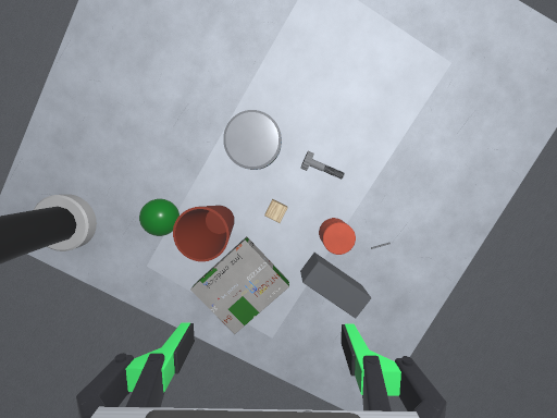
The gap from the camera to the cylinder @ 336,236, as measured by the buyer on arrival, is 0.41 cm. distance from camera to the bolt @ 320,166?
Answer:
Around 0.423 m
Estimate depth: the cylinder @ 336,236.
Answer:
0.41 cm can't be right. It looks like about 0.409 m.
